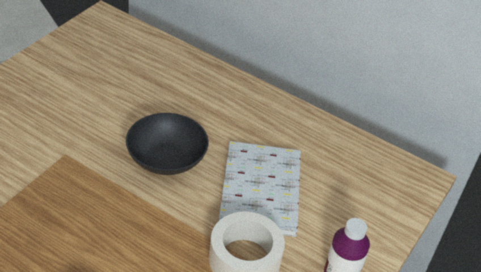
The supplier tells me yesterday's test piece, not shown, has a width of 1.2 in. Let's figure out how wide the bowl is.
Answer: About 5.5 in across.
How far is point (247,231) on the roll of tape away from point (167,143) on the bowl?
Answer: About 9.6 in apart.
